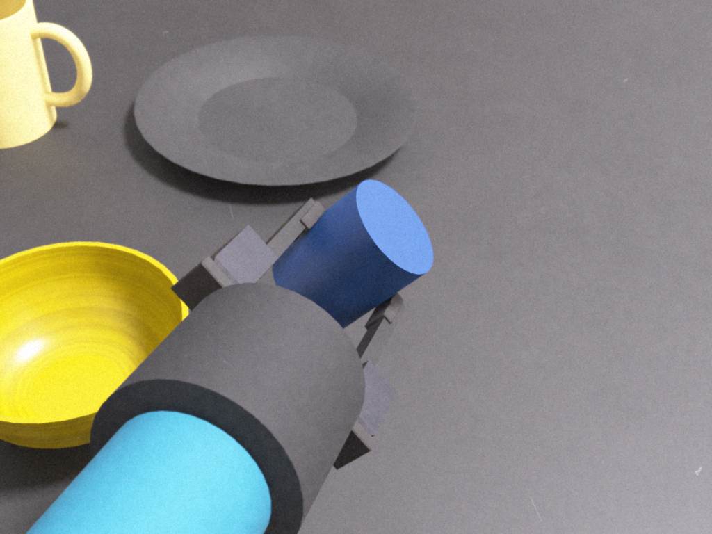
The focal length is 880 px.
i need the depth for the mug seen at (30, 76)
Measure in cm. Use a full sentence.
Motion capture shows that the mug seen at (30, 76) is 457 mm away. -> Seen from the camera, the mug seen at (30, 76) lies at a depth of 45.7 cm.
